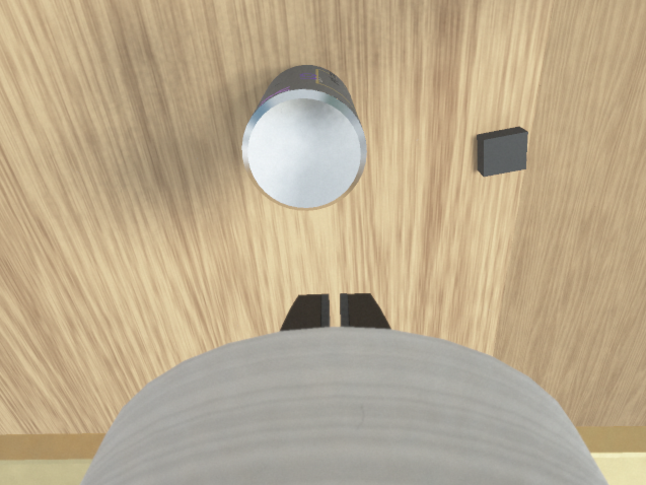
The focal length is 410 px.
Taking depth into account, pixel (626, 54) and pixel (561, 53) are 15.3 cm apart.
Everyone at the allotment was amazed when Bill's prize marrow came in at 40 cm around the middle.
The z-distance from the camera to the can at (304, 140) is 23.7 cm.
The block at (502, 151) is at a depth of 33.8 cm.
